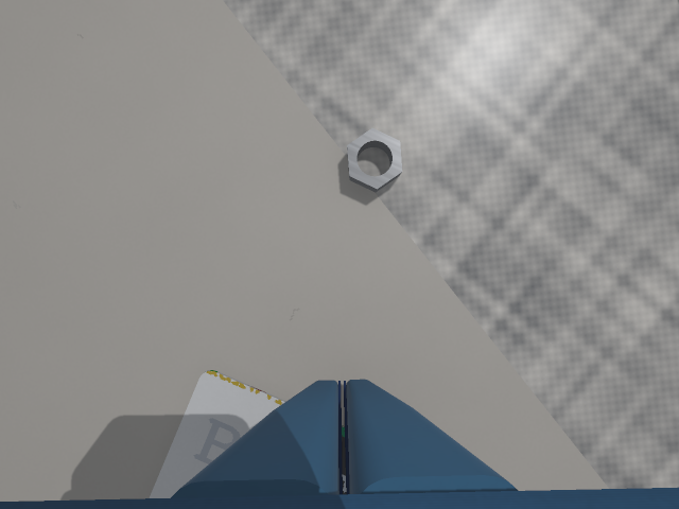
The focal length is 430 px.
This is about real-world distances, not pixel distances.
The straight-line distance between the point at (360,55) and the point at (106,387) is 10.9 centimeters.
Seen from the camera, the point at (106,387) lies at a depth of 11.3 centimeters.
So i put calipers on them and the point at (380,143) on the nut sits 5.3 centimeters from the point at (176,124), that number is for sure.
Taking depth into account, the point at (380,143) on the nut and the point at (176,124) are 5.3 centimeters apart.
